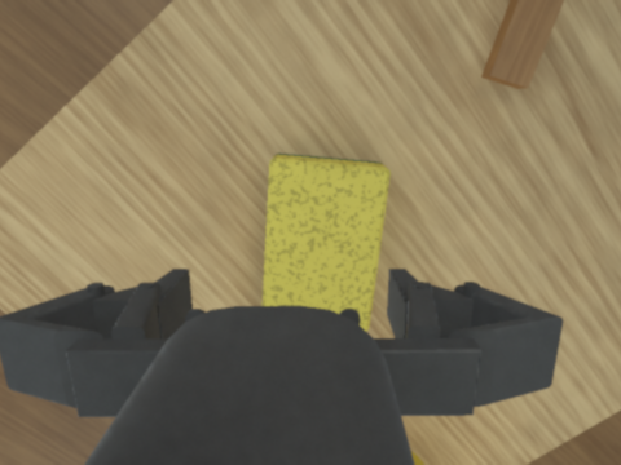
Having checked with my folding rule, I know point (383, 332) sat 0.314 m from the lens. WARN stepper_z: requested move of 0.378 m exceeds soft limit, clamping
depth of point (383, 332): 0.314 m
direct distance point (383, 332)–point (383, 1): 0.227 m
